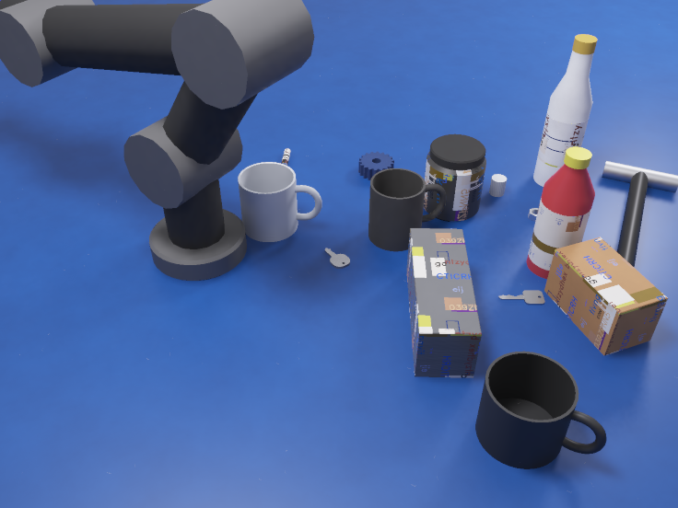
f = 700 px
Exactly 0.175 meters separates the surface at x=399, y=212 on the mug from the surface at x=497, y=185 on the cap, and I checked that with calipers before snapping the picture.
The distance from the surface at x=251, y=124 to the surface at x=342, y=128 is 0.132 meters.
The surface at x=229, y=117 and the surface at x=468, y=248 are 0.324 meters apart.
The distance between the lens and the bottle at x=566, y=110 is 0.822 meters.
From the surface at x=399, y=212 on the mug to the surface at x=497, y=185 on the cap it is 0.175 meters.
